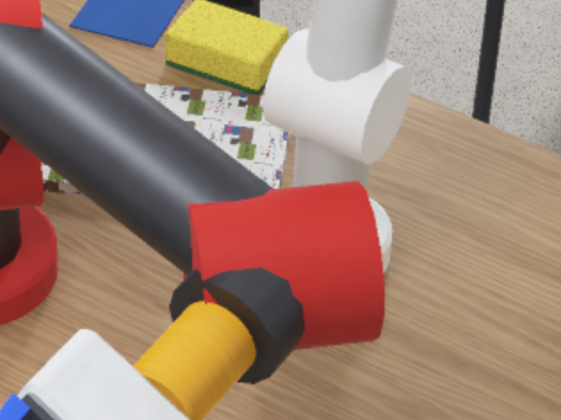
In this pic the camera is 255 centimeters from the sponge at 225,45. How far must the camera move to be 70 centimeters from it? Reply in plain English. Going by the figure you gave, it's 185 centimeters.
